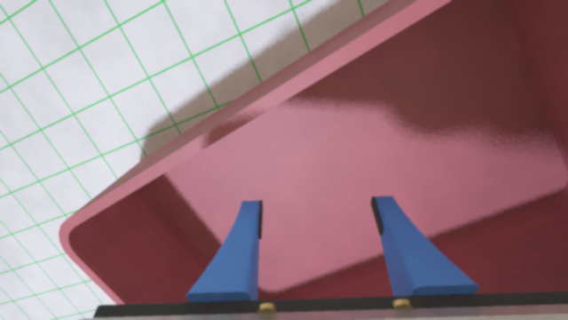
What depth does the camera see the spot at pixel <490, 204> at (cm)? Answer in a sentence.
The z-distance from the camera to the spot at pixel <490, 204> is 20 centimetres.

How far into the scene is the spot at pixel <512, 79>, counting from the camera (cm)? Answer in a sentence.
The distance between the lens and the spot at pixel <512, 79> is 17 centimetres.

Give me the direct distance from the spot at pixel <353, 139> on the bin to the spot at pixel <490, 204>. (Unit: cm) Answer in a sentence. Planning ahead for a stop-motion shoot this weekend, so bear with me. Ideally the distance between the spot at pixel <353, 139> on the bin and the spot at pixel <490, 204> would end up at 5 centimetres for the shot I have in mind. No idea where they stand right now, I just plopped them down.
The vector from the spot at pixel <353, 139> on the bin to the spot at pixel <490, 204> has a length of 9 centimetres.

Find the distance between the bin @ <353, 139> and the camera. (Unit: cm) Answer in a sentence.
The depth at the bin @ <353, 139> is 20 centimetres.

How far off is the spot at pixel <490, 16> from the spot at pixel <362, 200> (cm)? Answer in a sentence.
The direct distance between the spot at pixel <362, 200> and the spot at pixel <490, 16> works out to 12 centimetres.

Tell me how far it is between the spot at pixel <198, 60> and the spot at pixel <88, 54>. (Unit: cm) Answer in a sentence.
The Euclidean distance from the spot at pixel <198, 60> to the spot at pixel <88, 54> measures 7 centimetres.

